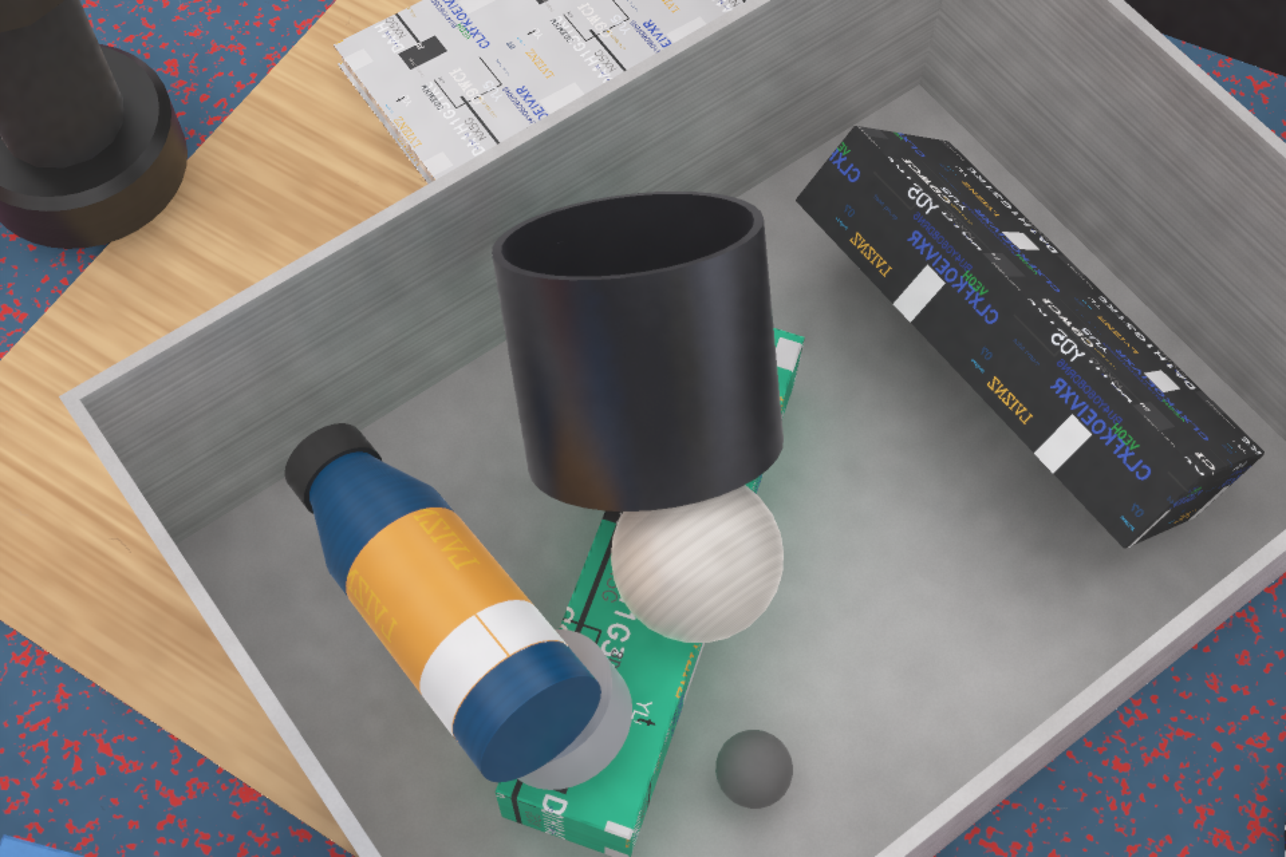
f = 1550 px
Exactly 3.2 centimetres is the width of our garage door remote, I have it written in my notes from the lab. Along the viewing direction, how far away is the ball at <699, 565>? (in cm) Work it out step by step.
Physical span ≈ 5.5 cm
Opposite edges: (617, 588), (783, 551)
Apparent span = sqrt((783 - 617)^2 + (588 - 551)^2) = 170 px
Depth = focal length * physical span / apparent span = 1550 * 5.5 / 170 = 50.1 cm
